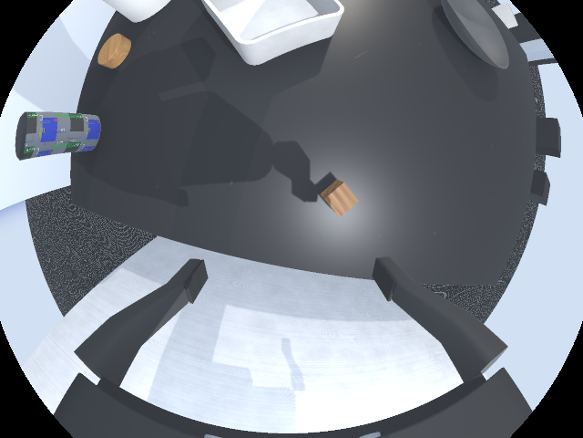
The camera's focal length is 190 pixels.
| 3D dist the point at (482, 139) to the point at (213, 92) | 391 mm |
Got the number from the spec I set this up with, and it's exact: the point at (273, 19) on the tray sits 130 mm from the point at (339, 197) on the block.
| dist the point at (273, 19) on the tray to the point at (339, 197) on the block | 130 mm |
